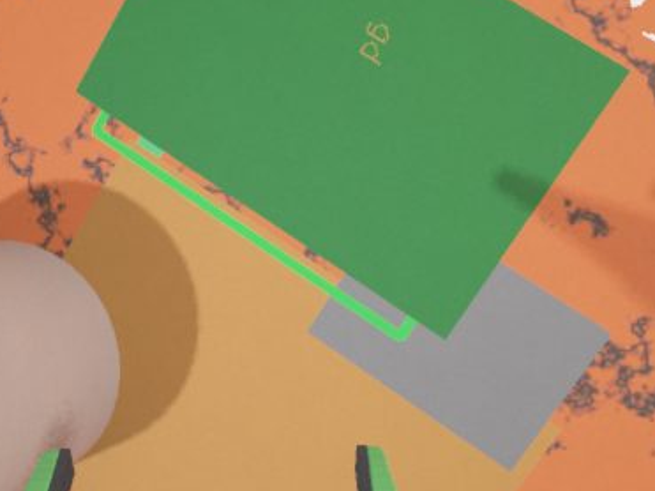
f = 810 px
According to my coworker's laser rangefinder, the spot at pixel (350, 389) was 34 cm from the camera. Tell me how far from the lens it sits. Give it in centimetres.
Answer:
34 cm
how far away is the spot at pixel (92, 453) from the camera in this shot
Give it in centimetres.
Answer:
37 cm
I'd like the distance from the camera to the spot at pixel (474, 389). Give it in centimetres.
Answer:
33 cm
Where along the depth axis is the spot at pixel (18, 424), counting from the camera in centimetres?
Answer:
28 cm
